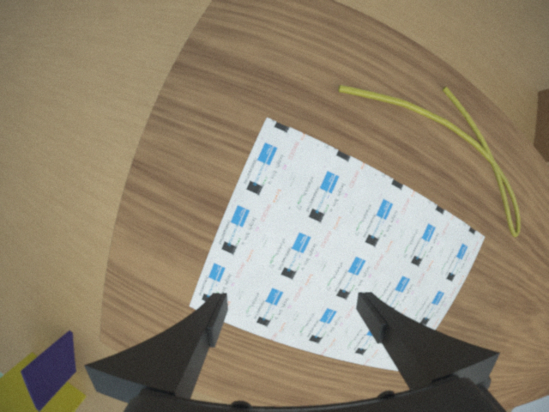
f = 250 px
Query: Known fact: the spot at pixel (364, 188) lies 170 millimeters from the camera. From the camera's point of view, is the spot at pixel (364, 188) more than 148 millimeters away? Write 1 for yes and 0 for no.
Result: 1
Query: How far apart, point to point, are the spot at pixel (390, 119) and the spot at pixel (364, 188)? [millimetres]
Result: 57
